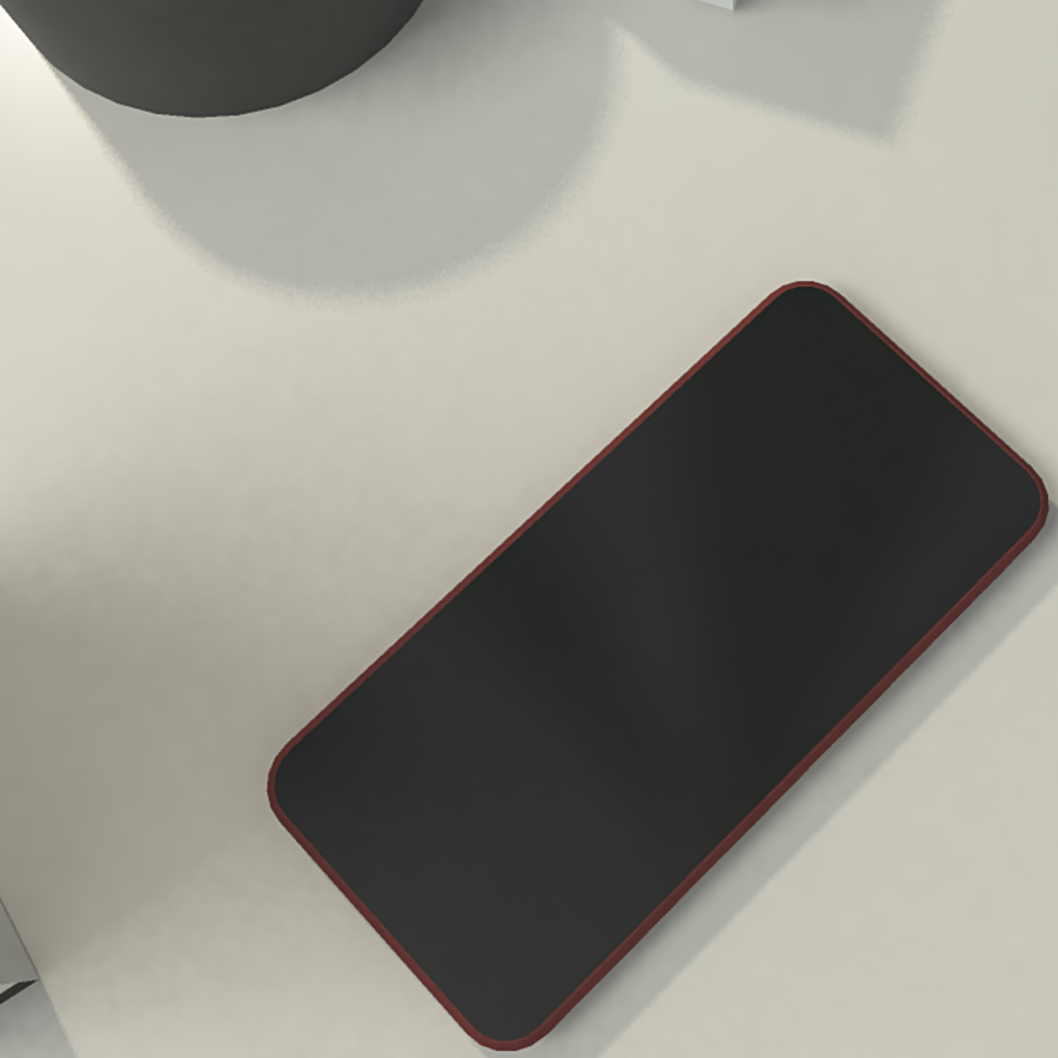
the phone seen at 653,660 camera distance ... 27 centimetres
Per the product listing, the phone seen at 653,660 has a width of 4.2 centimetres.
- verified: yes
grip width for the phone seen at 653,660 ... 4.2 centimetres
